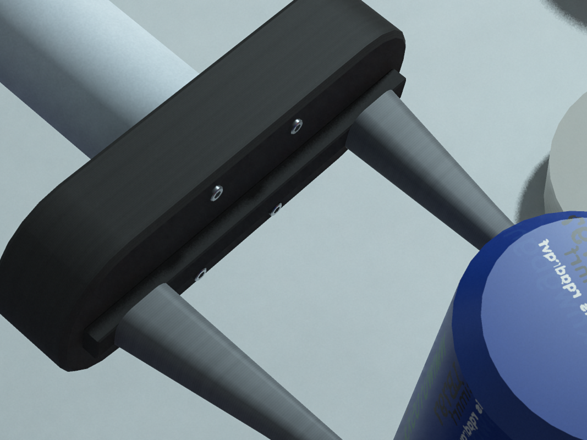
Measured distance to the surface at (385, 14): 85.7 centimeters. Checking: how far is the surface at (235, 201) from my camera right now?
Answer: about 54.9 centimeters
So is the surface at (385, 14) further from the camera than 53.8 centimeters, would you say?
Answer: yes
